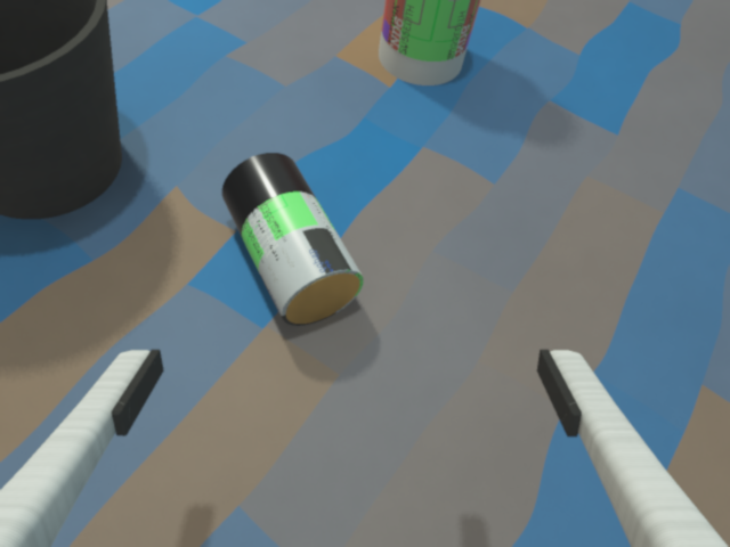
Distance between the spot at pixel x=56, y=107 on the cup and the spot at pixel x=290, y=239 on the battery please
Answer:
8.8 cm
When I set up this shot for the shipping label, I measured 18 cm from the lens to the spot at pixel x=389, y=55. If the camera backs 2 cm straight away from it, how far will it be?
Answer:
20 cm
